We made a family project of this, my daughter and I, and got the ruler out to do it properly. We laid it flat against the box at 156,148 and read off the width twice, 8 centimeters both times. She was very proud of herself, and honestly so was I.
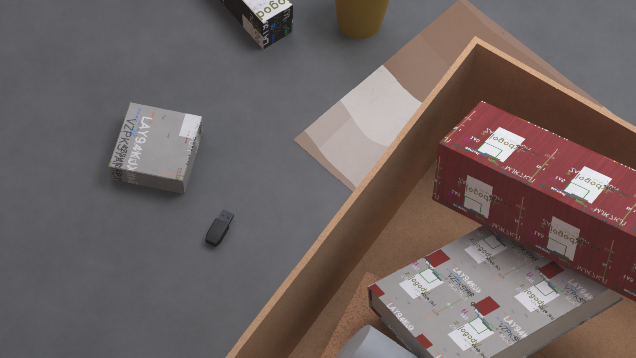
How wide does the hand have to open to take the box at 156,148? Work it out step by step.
Actual span = 8.0 cm, as given
No estimate is needed, so the answer is 8.0 cm.
